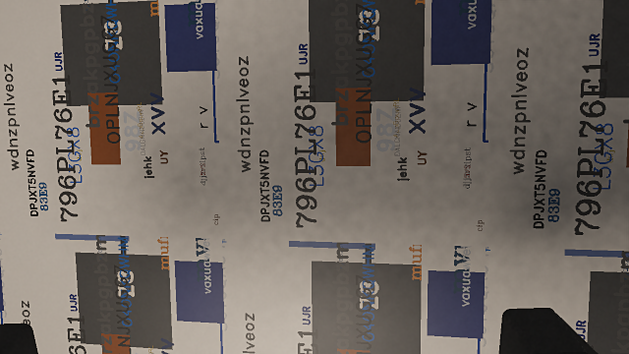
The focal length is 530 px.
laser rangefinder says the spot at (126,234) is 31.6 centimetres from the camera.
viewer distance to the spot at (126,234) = 31.6 centimetres.
